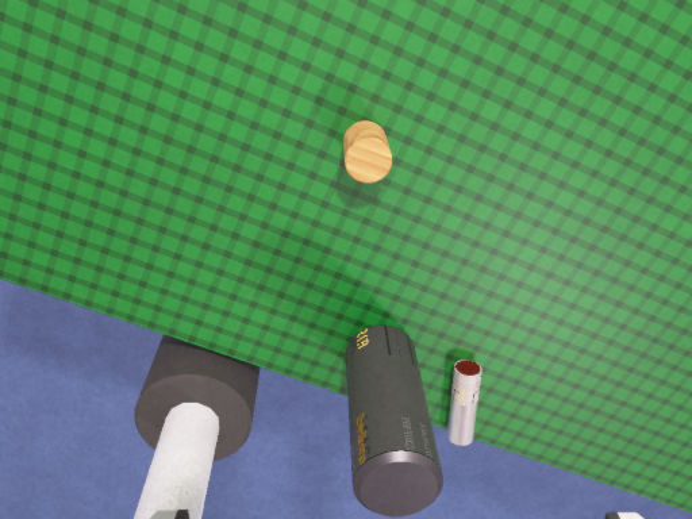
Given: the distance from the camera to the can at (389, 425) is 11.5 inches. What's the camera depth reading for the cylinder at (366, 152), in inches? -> 11.4 inches
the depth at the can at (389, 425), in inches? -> 11.5 inches
